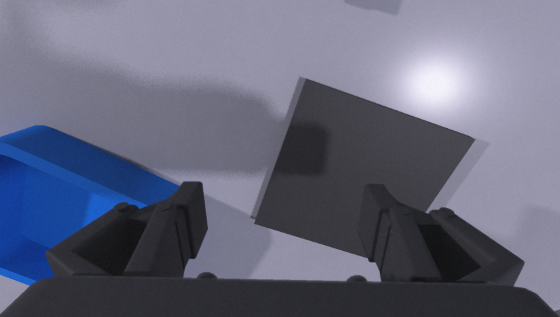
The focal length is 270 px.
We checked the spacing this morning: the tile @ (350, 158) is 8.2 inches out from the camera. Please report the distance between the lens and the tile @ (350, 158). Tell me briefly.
Depth: 8.2 inches.
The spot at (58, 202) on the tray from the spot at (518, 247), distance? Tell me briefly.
Straight line: 16.8 inches.
